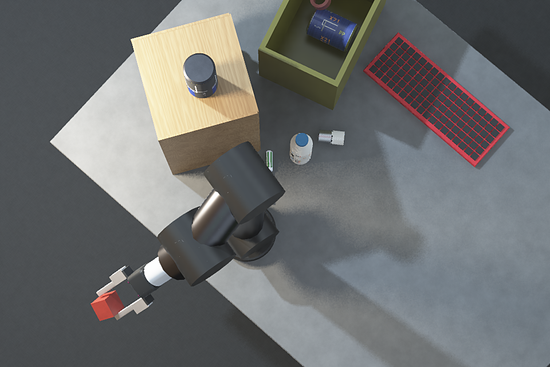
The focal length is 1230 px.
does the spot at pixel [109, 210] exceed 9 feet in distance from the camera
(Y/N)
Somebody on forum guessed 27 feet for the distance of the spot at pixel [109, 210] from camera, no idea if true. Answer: Y
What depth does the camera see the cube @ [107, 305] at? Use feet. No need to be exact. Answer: 8 feet
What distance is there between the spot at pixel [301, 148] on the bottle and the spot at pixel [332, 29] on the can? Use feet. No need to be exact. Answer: 1 foot
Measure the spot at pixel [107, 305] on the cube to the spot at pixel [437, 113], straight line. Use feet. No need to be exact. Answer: 3 feet
